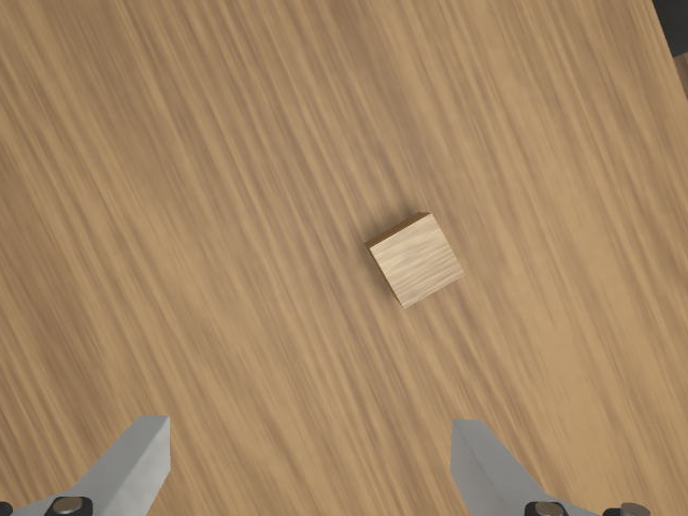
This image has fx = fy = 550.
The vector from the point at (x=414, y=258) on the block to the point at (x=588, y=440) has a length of 21 centimetres.
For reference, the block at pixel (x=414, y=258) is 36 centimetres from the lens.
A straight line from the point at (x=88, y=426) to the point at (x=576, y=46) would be 45.6 centimetres long.
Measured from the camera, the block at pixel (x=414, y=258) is 36 centimetres away.
